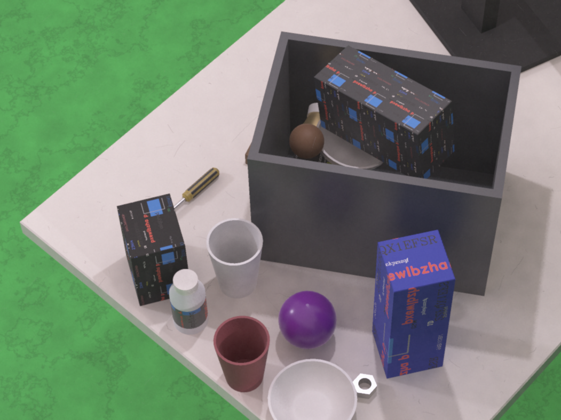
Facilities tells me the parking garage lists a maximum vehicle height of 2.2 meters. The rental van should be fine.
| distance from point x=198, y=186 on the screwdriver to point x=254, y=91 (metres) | 0.19 |
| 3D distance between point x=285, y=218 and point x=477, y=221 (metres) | 0.24 |
